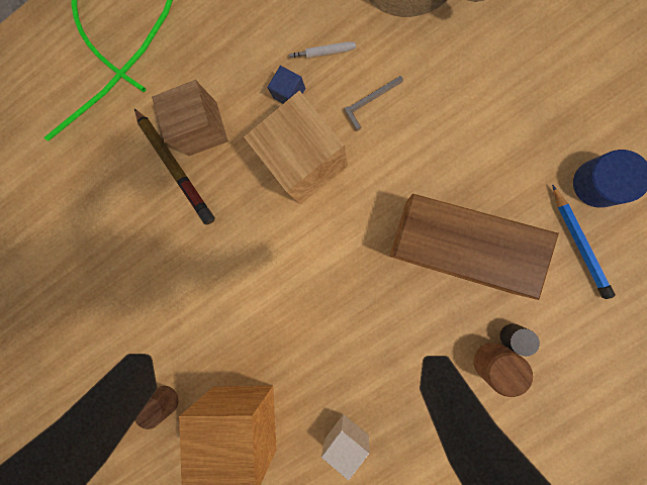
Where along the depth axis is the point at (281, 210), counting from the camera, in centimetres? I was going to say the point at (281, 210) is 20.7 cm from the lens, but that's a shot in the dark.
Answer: ~25.6 cm
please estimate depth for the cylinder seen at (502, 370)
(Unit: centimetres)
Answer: ~20.5 cm
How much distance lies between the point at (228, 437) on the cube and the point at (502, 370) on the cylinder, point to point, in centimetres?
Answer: ~17.9 cm
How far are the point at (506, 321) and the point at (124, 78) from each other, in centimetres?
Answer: ~36.3 cm
